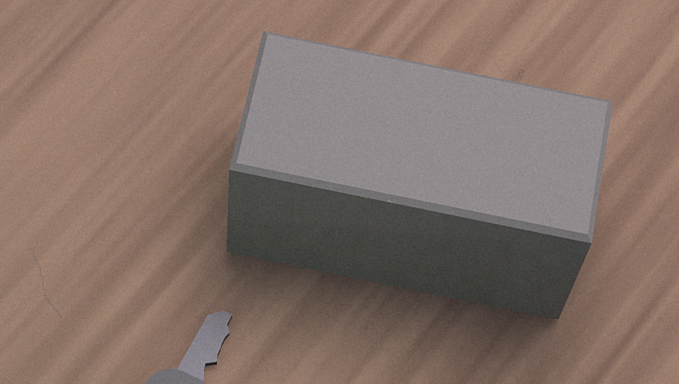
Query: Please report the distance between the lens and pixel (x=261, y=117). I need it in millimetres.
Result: ~493 mm
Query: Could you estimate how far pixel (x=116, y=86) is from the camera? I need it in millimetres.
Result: ~554 mm
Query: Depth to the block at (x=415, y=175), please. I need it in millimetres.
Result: ~489 mm
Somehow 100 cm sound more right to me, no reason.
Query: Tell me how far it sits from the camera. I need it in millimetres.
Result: ~489 mm
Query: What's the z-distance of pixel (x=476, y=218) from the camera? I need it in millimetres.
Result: ~486 mm
